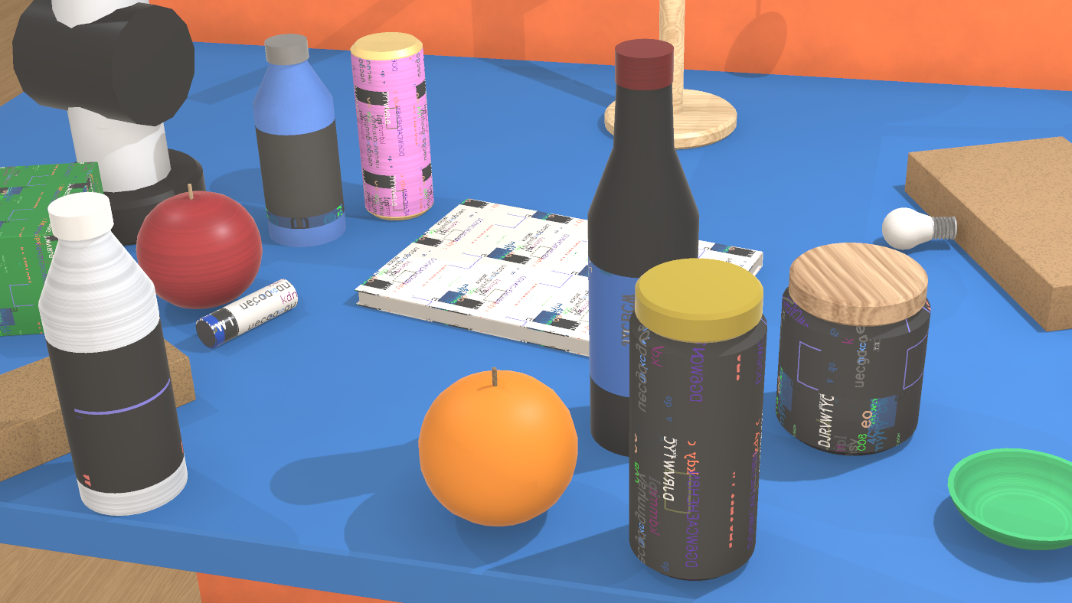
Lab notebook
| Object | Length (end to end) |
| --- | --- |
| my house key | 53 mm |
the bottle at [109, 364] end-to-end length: 178 mm.
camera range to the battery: 947 mm.
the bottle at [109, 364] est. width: 57 mm.
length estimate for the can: 140 mm.
